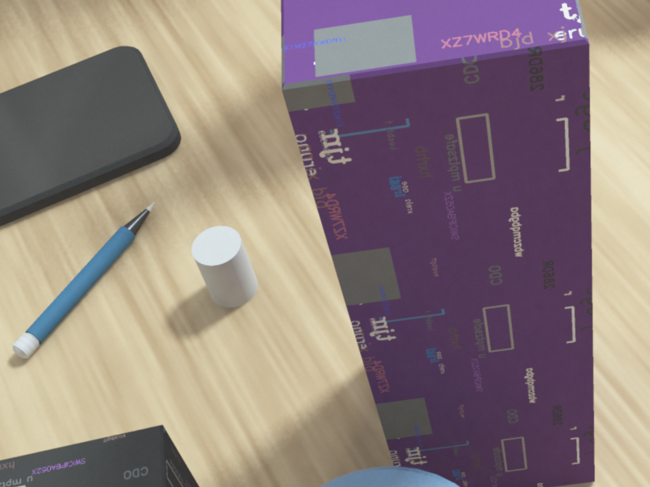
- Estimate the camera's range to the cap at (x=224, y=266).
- 44.3 centimeters
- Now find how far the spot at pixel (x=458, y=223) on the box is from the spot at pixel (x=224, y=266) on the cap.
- 17.7 centimeters
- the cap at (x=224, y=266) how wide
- 1.8 centimeters
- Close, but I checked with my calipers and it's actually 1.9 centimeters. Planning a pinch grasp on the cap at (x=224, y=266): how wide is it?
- 1.9 centimeters
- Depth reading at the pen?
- 48.5 centimeters
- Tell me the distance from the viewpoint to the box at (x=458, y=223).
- 29.4 centimeters
